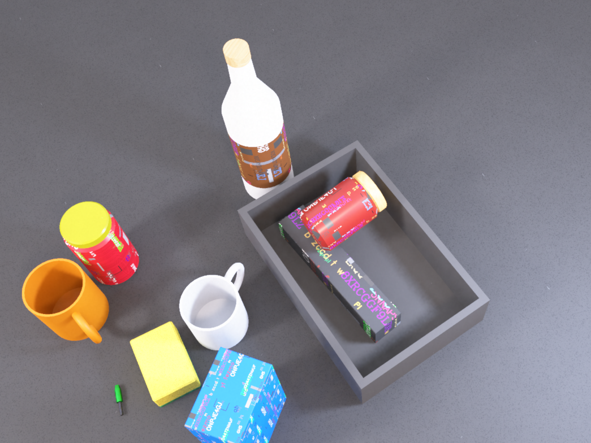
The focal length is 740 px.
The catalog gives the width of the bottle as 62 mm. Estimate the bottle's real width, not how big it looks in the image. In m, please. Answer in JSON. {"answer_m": 0.062}
